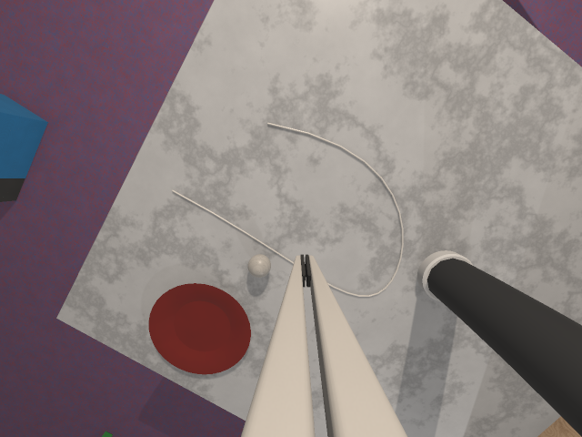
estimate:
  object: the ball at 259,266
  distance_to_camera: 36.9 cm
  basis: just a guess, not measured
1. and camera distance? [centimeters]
36.5 cm
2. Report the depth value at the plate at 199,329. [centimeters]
42.9 cm
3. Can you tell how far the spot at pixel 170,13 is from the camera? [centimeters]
101.6 cm
